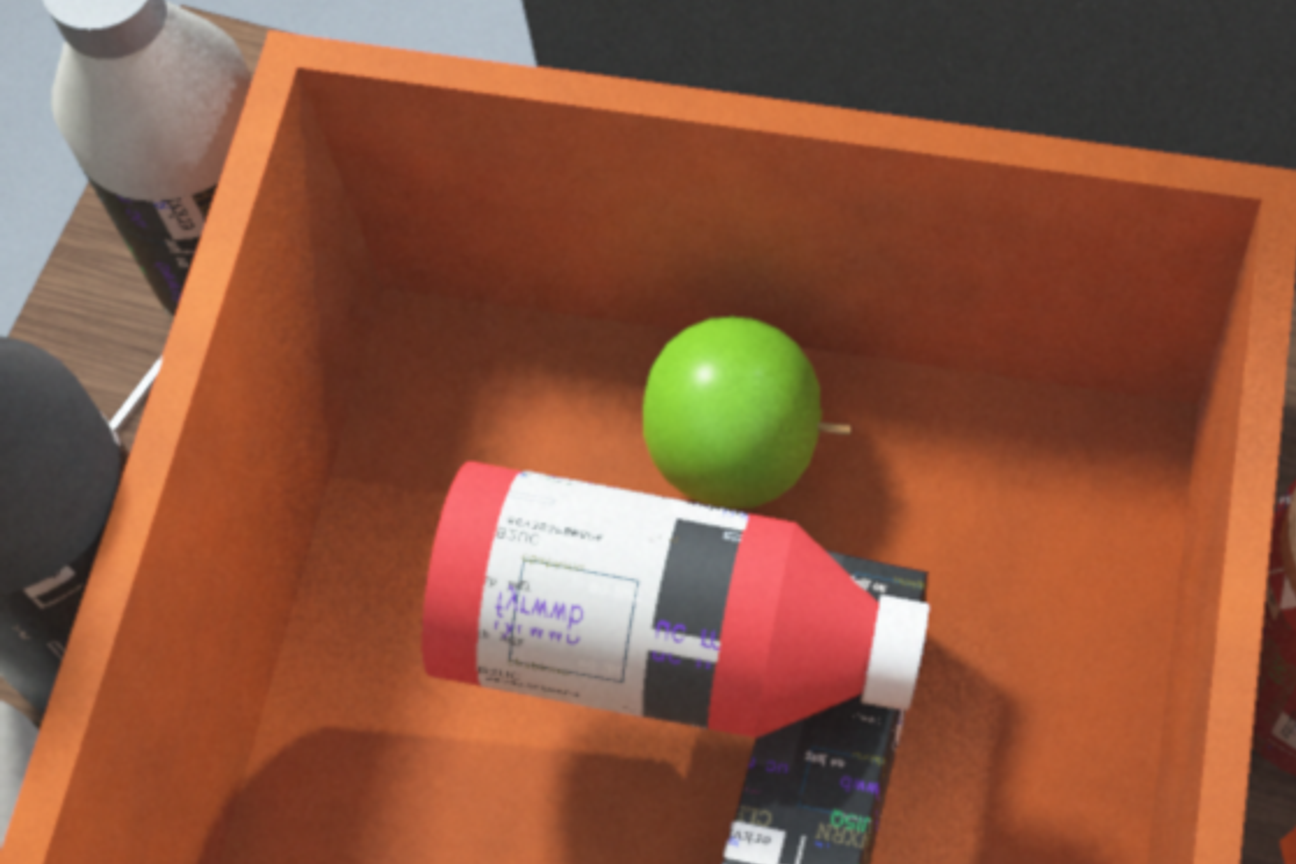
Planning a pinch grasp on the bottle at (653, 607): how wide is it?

Around 5.9 cm, I'd say.

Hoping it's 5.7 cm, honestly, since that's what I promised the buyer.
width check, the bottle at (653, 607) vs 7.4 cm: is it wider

No.

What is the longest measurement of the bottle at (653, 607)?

About 13.2 cm.

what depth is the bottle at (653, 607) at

Maybe 54.5 cm.

